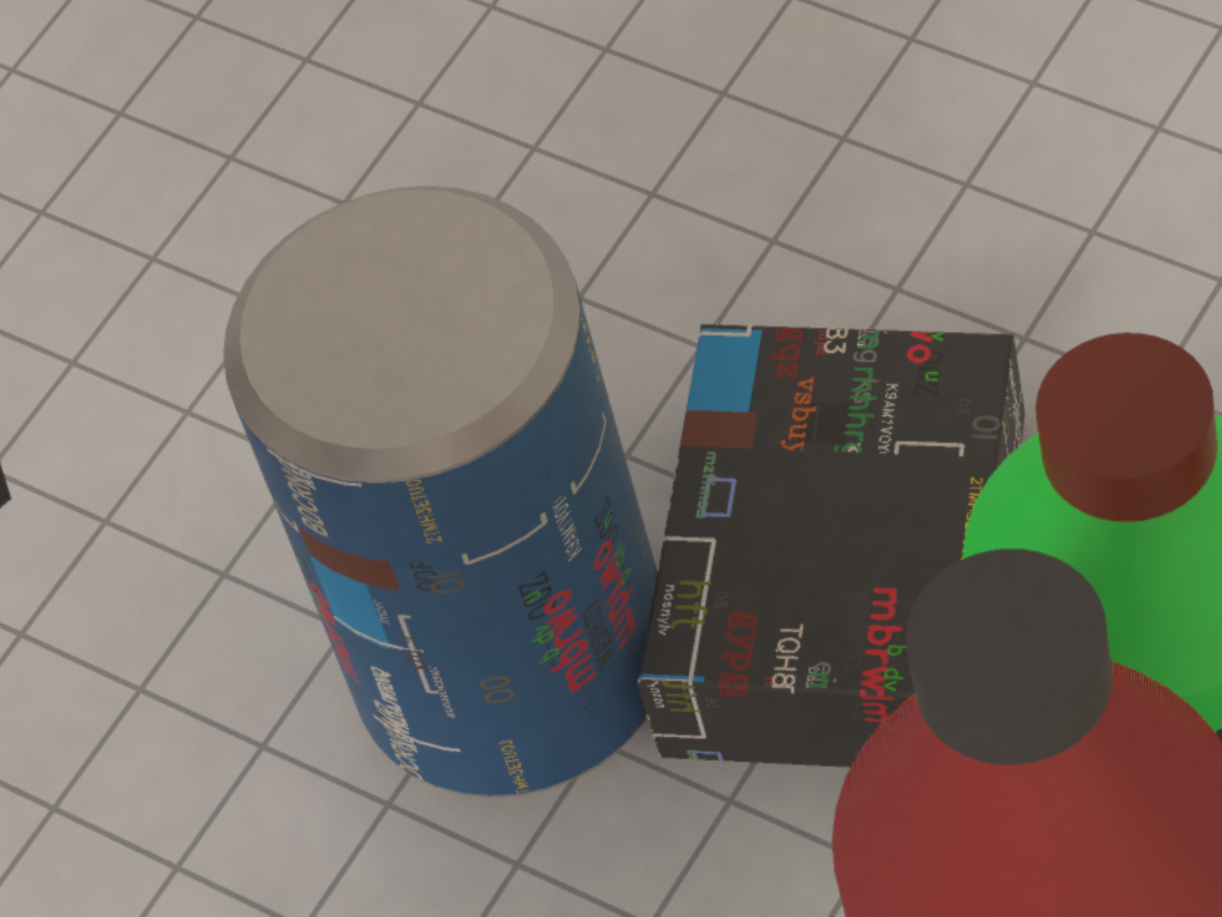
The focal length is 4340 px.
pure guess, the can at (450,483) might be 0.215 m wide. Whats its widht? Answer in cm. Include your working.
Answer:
Distance ≈ 80.8 cm
Edges: (296, 556), (615, 428)
Size in the image = √((615 - 296)² + (556 - 428)²) = 344 px
Physical size = distance · size in the image / focal length = 80.8 · 344 / 4340 = 6.4 cm
